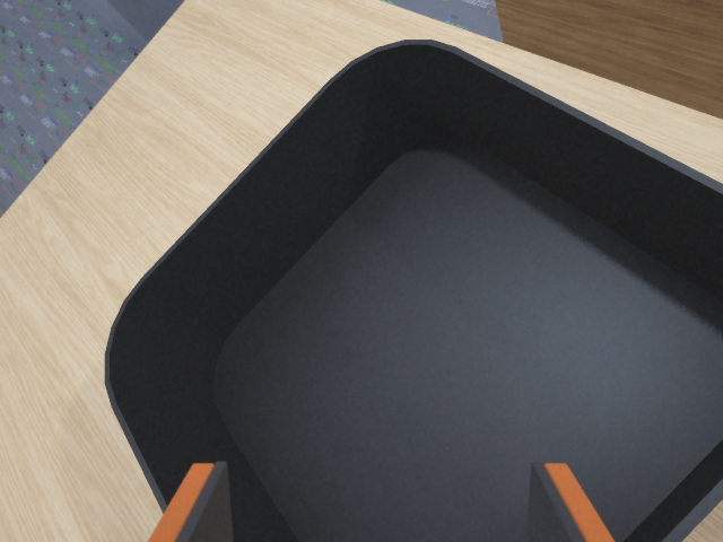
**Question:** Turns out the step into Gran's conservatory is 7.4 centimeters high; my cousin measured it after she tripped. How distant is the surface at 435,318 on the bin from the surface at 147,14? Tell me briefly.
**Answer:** Around 149.8 centimeters, point to point.

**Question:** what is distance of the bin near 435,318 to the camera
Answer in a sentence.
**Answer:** It's 27.3 centimeters away.

